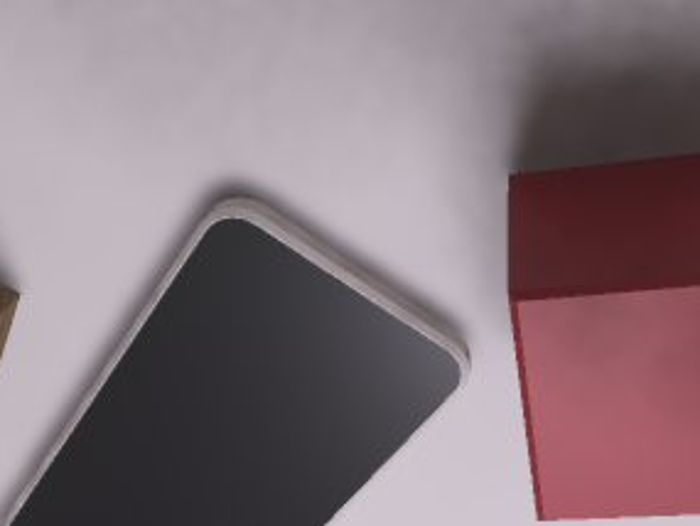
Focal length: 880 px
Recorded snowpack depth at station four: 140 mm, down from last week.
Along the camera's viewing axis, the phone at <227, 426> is 230 mm out.
